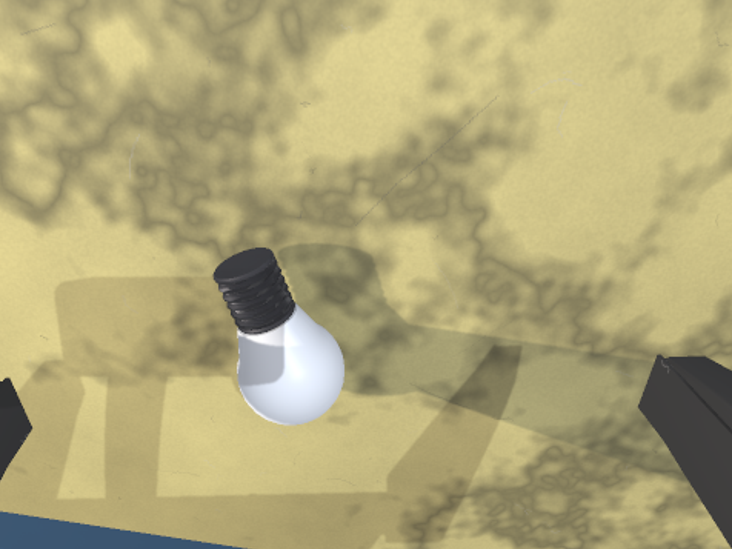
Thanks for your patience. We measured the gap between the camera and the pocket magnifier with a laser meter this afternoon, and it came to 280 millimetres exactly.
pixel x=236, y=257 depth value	108 millimetres.
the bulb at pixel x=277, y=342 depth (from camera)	106 millimetres.
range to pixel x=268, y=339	105 millimetres.
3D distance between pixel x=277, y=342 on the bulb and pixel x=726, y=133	101 millimetres.
